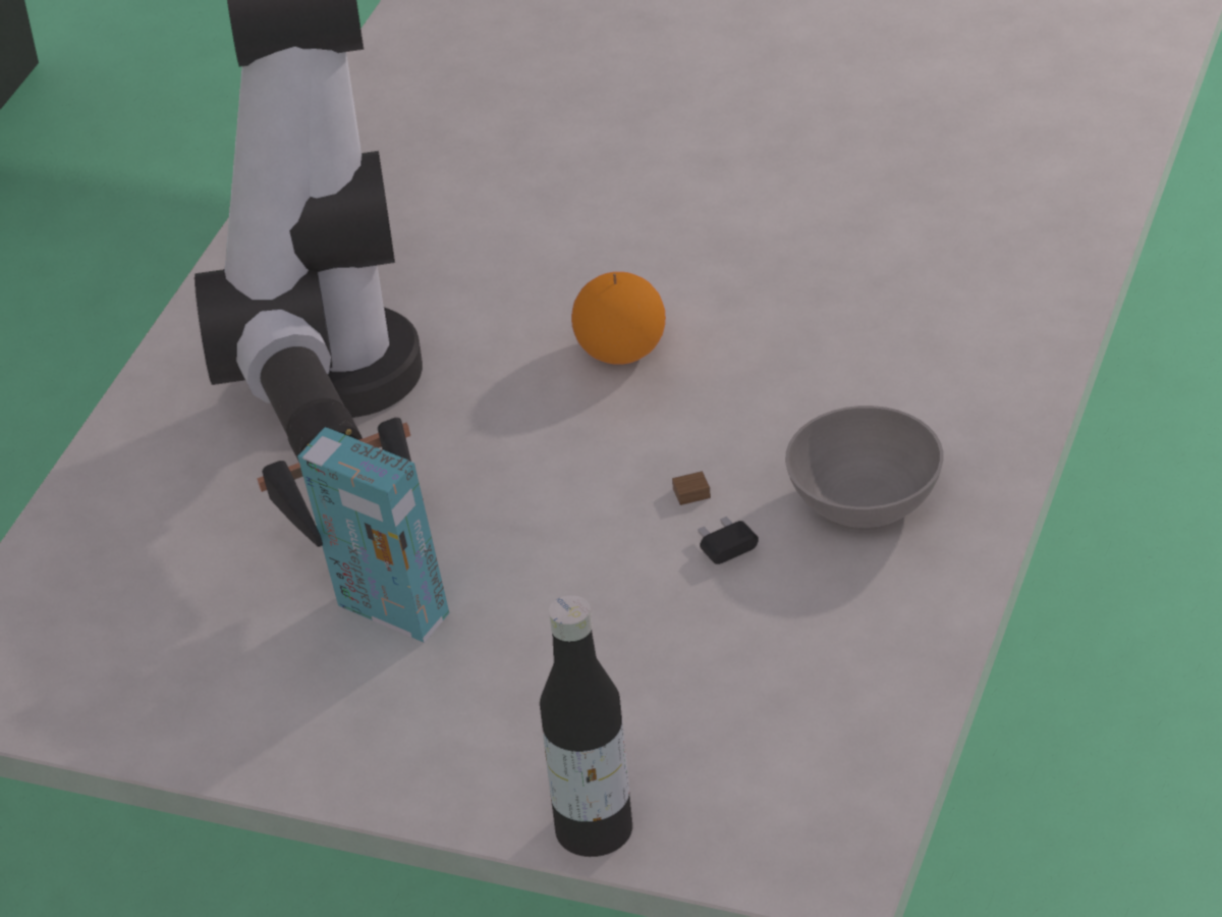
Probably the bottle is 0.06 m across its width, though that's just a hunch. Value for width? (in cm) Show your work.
Depth ≈ 238.3 cm
Opposite edges: (542, 730), (623, 721)
Span in pixels = √((623 - 542)² + (730 - 721)²) = 81 px
Focal length ≈ 3230 px
Real span = depth × span in pixels / focal length = 238.3 × 81 / 3230 = 6.0 cm
